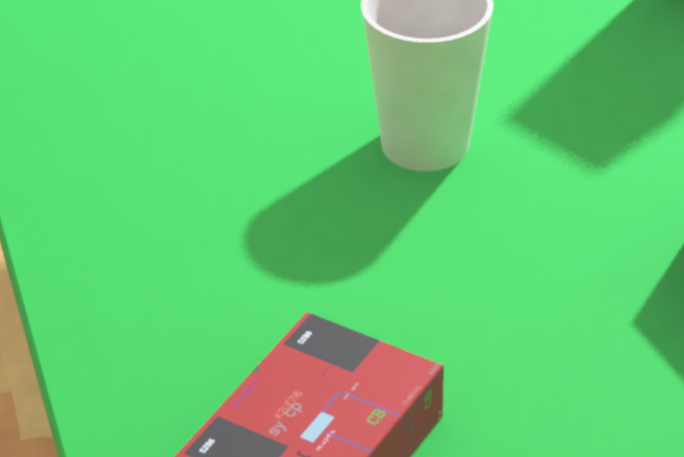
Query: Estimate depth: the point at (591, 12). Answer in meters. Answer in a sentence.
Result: Measured from the camera, the point at (591, 12) is 1.482 meters away.
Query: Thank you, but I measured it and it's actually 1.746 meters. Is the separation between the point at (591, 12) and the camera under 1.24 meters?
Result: No.
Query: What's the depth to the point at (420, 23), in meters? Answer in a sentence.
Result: Measured from the camera, the point at (420, 23) is 1.59 meters away.
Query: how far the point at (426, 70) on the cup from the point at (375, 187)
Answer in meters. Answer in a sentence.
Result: The direct distance between the point at (426, 70) on the cup and the point at (375, 187) works out to 0.106 meters.
